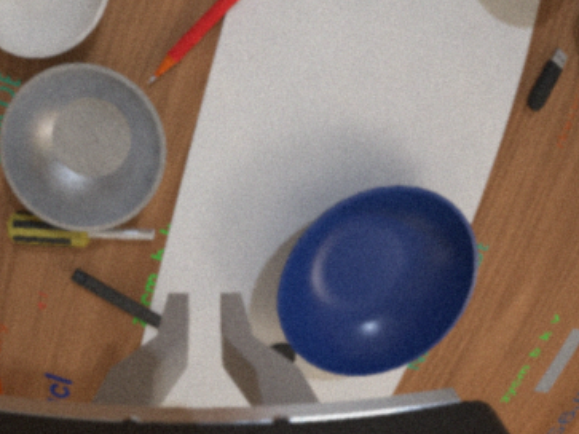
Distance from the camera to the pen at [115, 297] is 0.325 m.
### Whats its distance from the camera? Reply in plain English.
It's 0.325 m, as stated.

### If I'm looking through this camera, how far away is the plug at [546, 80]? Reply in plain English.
0.333 m from the camera.

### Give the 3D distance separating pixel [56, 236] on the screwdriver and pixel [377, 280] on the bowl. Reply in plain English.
I get 0.224 m.

